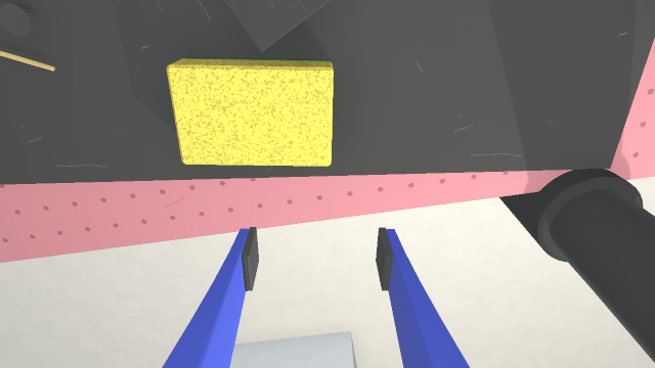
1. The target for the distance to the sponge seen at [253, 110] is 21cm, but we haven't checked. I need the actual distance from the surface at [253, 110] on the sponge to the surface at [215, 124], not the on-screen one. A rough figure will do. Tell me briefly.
Roughly 3cm.
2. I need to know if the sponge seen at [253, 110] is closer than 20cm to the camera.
nope
